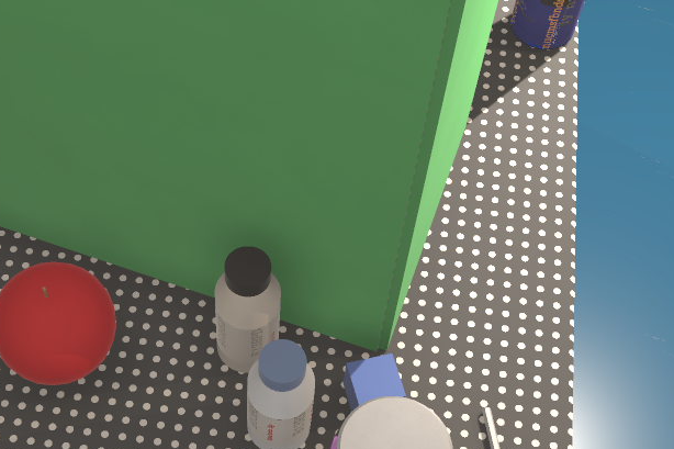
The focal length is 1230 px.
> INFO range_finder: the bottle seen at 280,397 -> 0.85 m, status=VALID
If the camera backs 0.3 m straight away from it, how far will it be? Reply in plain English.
That comes to 1.15 m.
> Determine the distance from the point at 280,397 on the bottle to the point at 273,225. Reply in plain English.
A straight line from the point at 280,397 on the bottle to the point at 273,225 would be 0.121 m long.
